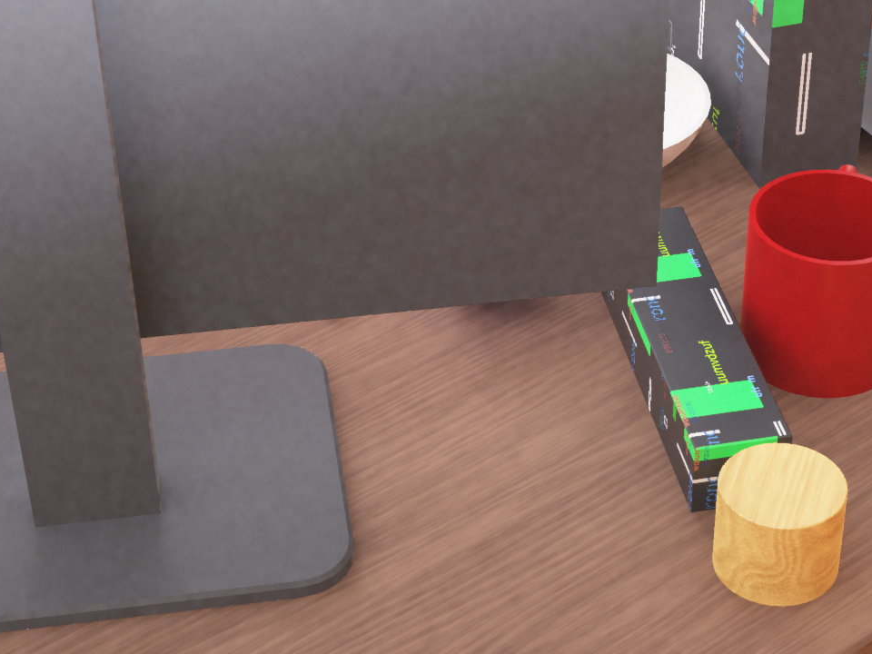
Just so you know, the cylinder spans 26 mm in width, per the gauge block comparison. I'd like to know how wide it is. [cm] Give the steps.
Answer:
Real size ≈ 2.6 cm (as stated)
Answer: 2.6 cm
